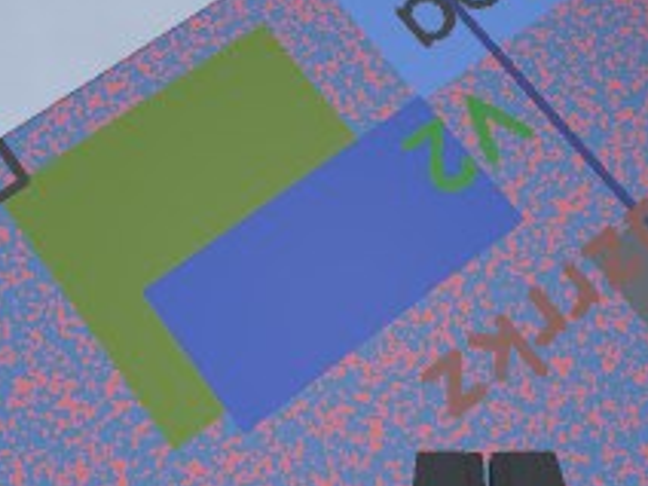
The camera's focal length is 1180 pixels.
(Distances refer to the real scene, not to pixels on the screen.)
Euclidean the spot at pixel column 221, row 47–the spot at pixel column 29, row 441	3.9 inches
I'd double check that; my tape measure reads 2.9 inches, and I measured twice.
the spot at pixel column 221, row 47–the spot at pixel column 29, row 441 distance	2.9 inches
